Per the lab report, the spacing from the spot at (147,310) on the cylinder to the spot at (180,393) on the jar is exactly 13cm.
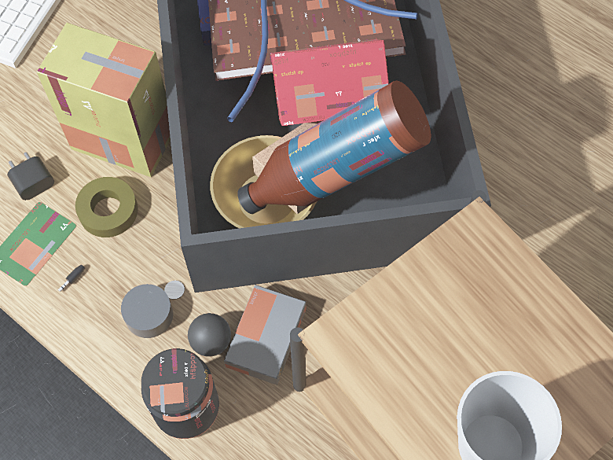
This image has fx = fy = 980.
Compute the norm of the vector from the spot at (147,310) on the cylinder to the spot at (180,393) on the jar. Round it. 13cm.
